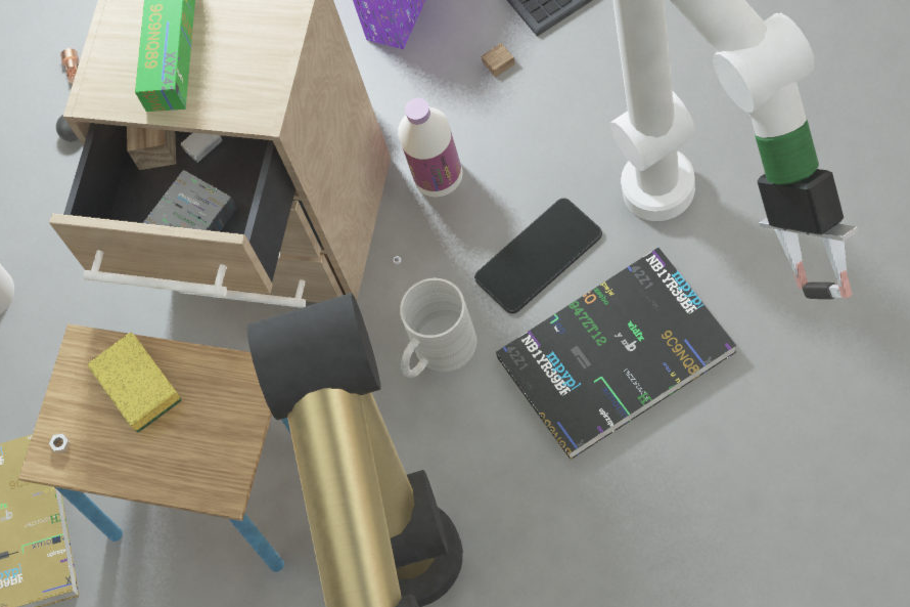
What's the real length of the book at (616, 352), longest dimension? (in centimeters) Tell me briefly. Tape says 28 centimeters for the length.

28 centimeters, as you mentioned.

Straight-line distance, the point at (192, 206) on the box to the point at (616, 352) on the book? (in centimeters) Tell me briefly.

63 centimeters

